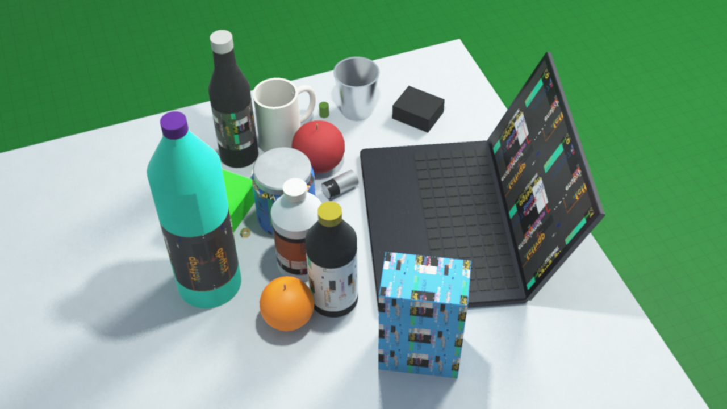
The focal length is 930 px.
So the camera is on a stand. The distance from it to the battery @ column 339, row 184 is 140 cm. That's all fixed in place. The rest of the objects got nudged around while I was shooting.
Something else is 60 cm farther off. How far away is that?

It works out to 200 cm.

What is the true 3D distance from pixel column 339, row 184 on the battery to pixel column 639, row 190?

145.2 cm

